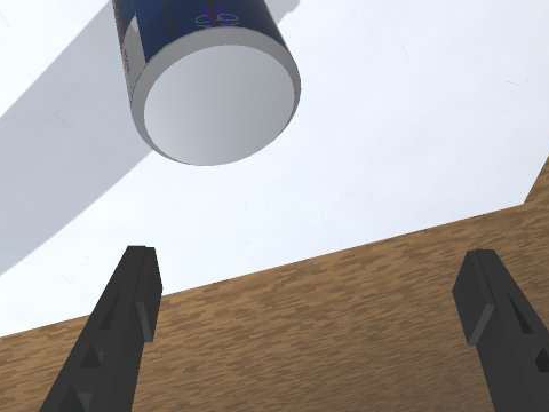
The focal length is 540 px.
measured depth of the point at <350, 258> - 186.2 cm.
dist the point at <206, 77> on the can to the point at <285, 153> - 22.6 cm.
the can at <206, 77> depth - 19.3 cm.
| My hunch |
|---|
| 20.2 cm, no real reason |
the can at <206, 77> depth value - 19.3 cm.
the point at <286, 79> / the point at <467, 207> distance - 40.1 cm.
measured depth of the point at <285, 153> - 41.7 cm.
